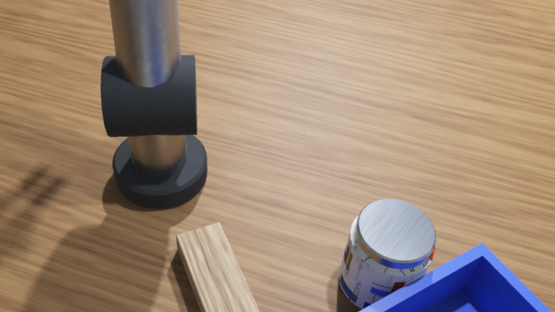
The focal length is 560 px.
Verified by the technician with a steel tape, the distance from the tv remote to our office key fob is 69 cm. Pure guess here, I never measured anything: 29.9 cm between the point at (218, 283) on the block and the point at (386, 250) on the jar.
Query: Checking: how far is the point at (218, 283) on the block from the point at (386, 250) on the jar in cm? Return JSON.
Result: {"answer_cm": 18.6}
